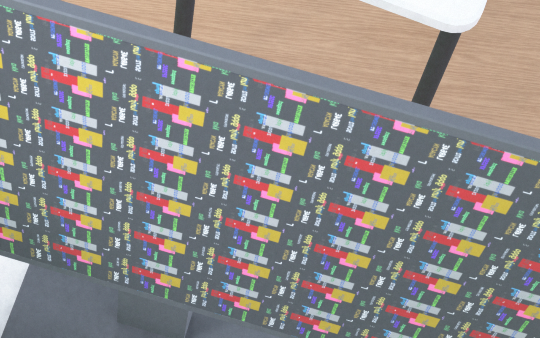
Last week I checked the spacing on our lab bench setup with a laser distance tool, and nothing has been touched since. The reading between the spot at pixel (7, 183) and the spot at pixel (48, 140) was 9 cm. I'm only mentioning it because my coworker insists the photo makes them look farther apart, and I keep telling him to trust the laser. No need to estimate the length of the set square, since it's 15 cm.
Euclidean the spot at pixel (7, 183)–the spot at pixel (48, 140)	9 cm.
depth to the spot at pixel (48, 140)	89 cm.
